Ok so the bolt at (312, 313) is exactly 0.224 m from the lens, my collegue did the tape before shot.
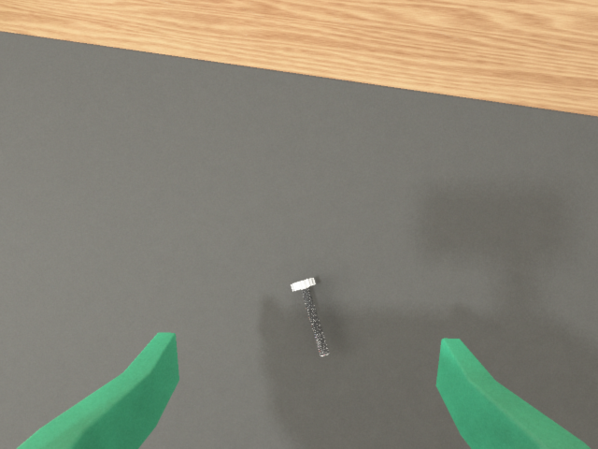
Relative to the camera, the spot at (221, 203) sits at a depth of 0.253 m.
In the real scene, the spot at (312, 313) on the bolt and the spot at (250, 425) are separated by 0.08 m, point to point.
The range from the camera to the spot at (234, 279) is 0.245 m.
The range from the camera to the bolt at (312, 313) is 0.224 m.
